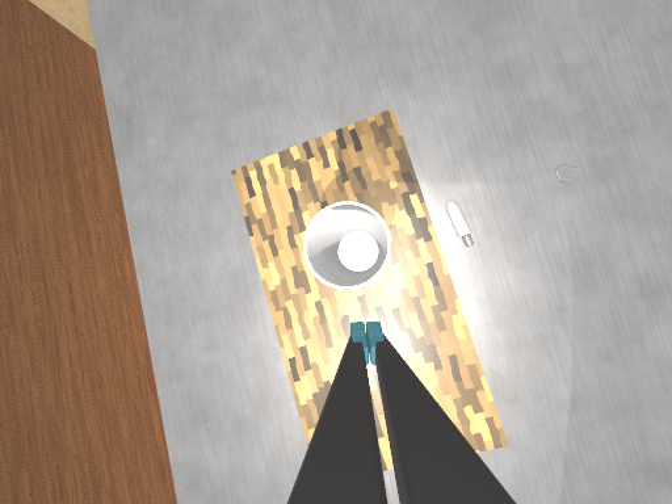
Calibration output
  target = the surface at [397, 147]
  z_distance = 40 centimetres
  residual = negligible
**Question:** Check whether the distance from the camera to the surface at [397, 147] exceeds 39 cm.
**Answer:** yes

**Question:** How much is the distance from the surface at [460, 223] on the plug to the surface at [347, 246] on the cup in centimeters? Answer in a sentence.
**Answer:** I get 14.2 cm.

